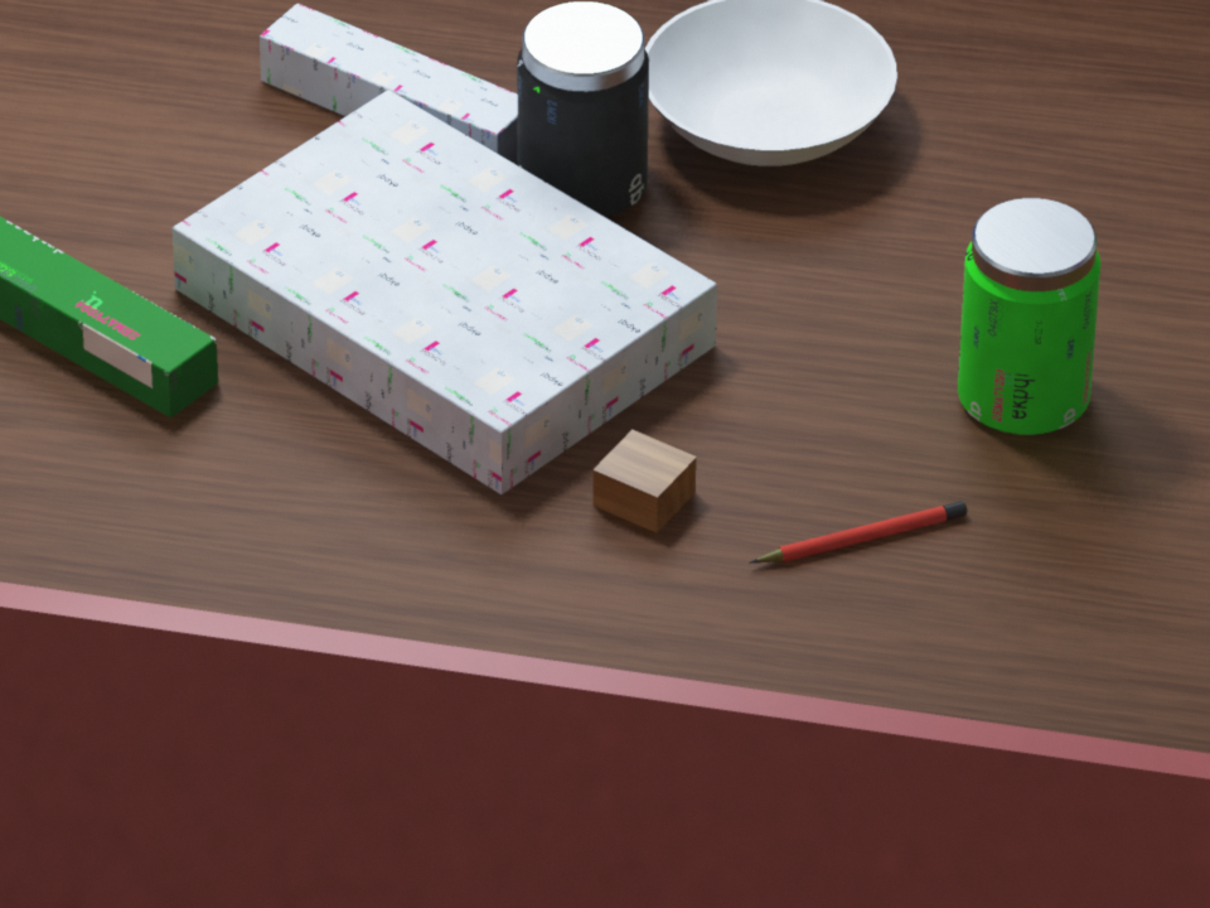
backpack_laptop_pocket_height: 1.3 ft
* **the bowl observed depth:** 13.4 ft
